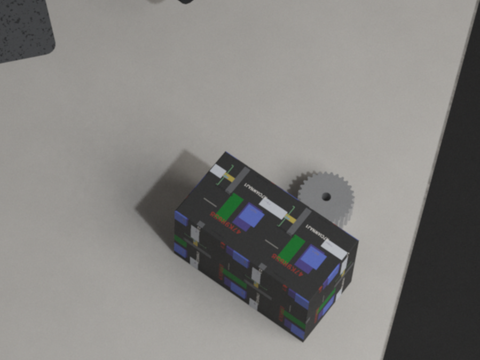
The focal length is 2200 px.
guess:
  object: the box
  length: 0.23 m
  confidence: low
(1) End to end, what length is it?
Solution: 0.14 m
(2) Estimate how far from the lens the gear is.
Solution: 1.68 m
